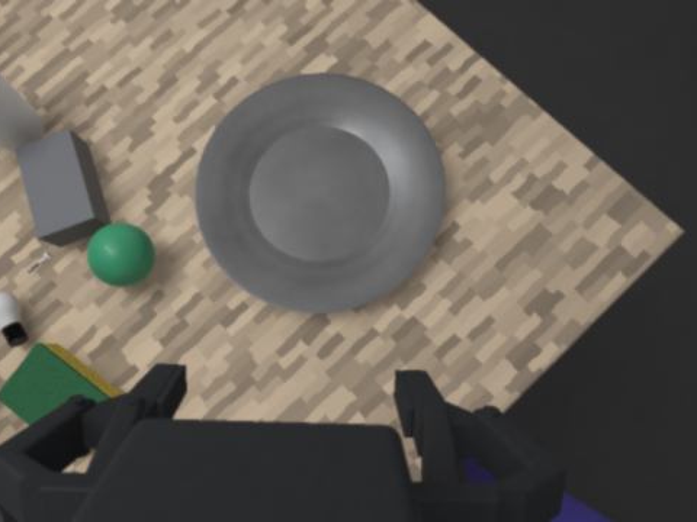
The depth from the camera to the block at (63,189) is 45.6 centimeters.
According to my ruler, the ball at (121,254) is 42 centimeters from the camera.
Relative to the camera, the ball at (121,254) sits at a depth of 42 centimeters.
